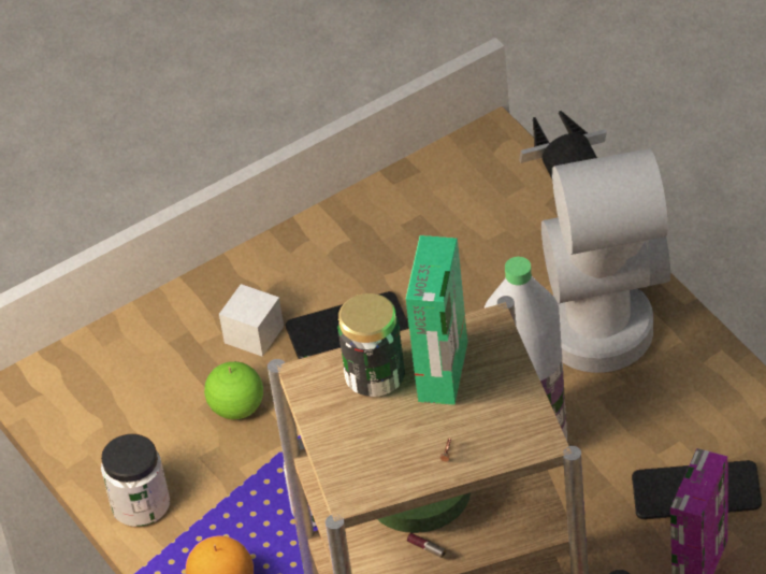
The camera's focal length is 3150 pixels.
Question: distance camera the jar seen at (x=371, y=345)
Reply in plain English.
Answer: Relative to the camera, the jar seen at (x=371, y=345) sits at a depth of 10.6 feet.

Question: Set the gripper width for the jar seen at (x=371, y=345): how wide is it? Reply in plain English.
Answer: For the jar seen at (x=371, y=345), the width is 0.2 feet.

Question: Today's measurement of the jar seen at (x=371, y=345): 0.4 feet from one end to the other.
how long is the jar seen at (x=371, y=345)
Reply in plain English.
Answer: The overall length of the jar seen at (x=371, y=345) works out to 0.4 feet.

